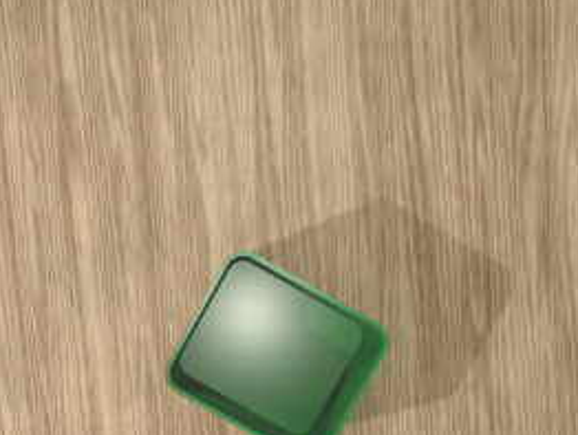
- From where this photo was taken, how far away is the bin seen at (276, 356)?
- 0.476 m
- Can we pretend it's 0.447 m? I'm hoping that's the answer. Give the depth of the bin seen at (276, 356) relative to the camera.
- 0.476 m
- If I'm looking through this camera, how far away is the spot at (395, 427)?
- 0.479 m
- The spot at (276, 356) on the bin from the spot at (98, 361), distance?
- 0.134 m
